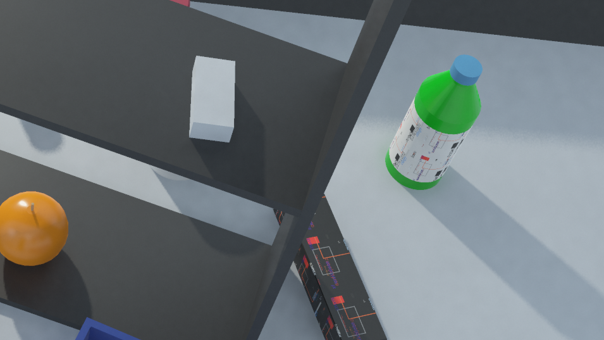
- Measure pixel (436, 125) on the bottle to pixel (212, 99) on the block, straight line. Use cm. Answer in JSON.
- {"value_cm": 38}
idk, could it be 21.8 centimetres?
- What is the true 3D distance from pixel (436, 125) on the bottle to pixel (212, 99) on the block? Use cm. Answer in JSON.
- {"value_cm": 38}
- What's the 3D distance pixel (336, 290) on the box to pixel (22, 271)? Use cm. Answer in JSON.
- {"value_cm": 30.4}
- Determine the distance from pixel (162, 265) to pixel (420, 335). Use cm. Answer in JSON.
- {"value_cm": 27}
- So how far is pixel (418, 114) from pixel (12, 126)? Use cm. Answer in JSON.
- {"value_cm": 42.5}
